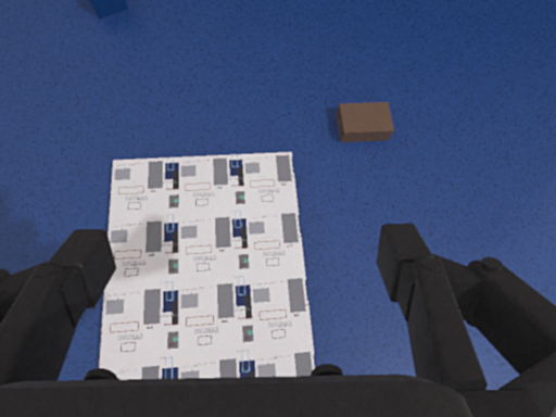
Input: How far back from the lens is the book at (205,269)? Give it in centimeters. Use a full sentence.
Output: The distance from the camera to the book at (205,269) is 29.4 centimeters.
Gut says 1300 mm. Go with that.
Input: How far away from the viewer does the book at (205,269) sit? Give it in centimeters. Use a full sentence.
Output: The range from the camera to the book at (205,269) is 29.4 centimeters.
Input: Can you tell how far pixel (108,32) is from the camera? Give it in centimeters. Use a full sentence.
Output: Pixel (108,32) is at a depth of 37.9 centimeters.
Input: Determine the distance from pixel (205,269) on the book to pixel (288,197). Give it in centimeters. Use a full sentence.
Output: Between pixel (205,269) on the book and pixel (288,197), the distance is 8.7 centimeters.
